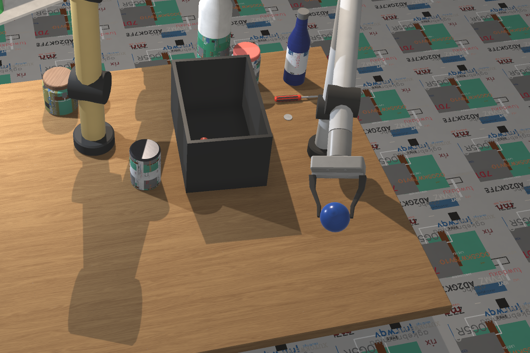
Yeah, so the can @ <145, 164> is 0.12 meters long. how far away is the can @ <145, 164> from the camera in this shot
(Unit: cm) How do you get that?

Physical size ≈ 12.0 cm (given)
Edges: (145, 139), (145, 190)
Size in the image = 190 − 139 = 51 px
Focal length ≈ 870 px
Distance from the camera = focal length × physical size ÷ size in the image = 870 × 12.0 ÷ 51 = 204.7 cm
